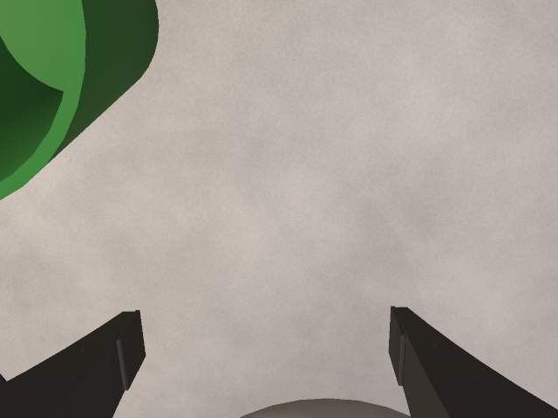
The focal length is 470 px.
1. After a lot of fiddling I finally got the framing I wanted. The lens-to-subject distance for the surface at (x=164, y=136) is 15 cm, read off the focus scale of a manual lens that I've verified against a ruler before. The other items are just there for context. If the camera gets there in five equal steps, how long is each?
3 cm.
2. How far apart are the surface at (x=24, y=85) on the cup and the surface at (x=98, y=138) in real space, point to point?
2.4 cm.
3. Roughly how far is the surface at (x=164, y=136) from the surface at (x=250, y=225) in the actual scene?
3.9 cm.
